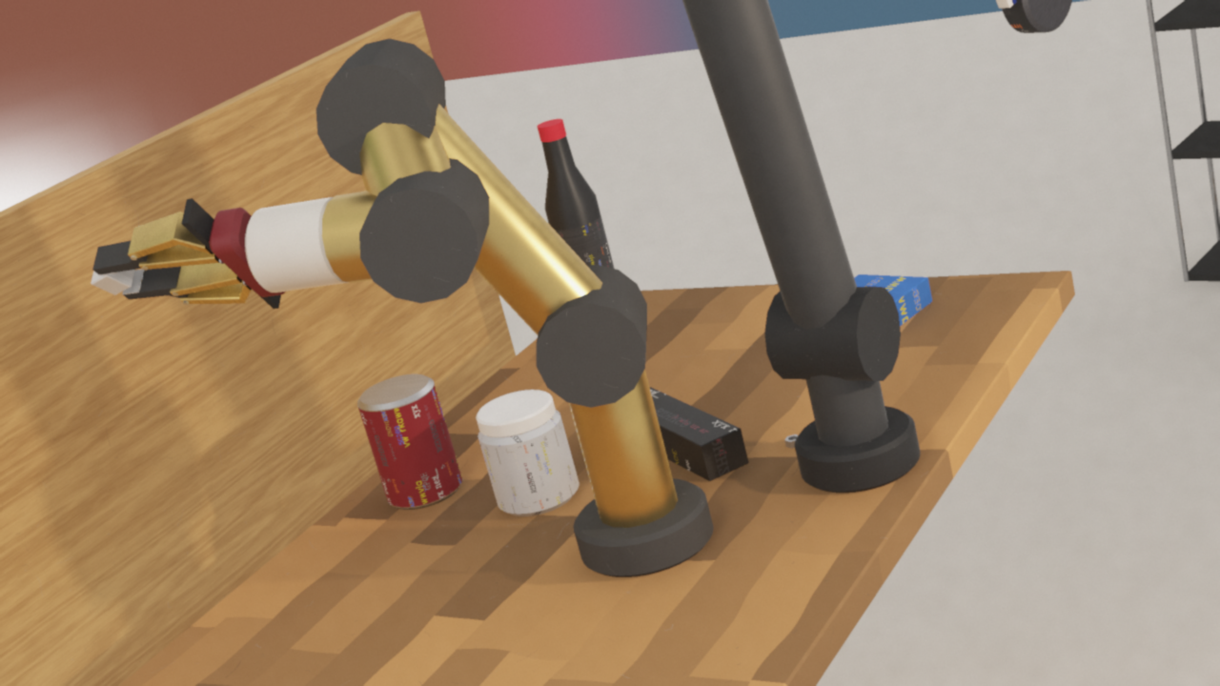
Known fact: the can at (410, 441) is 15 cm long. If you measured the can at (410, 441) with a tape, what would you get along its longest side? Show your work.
True size = 15.0 cm (your figure)
So the length is 15.0 cm.
